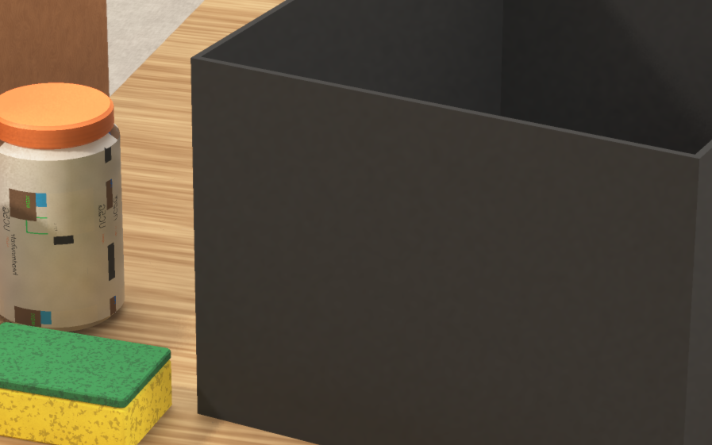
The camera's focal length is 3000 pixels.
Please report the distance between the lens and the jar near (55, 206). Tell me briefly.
It's 180 centimeters away.
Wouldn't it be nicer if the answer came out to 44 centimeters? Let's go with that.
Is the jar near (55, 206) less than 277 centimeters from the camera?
Yes.
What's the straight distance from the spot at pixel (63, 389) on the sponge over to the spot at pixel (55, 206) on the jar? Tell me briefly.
roughly 15 centimeters
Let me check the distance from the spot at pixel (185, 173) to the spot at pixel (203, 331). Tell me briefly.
The distance is about 36 centimeters.
